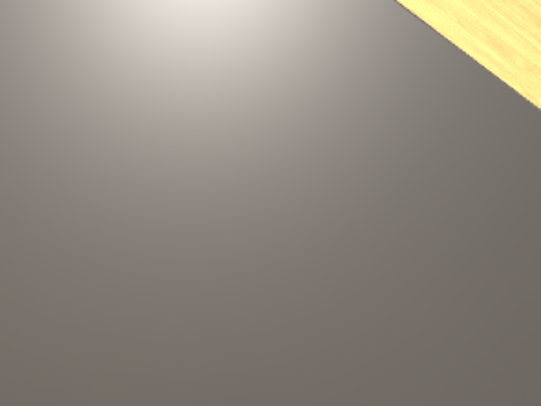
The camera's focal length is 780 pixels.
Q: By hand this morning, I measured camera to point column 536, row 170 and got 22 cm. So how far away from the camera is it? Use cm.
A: 22 cm
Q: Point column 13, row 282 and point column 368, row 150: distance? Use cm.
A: about 9.8 cm
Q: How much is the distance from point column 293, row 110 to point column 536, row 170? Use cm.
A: about 7 cm
